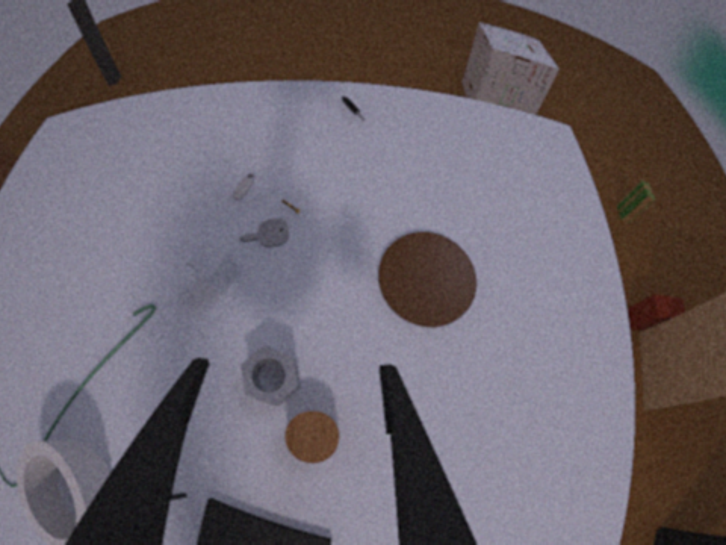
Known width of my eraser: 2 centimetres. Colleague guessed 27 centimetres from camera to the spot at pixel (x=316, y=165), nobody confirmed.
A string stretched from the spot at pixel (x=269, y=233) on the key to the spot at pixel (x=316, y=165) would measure 9 centimetres.
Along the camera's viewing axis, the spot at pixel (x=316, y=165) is 31 centimetres out.
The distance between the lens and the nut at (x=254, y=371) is 22 centimetres.
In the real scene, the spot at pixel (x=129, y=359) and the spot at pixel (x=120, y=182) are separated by 22 centimetres, point to point.
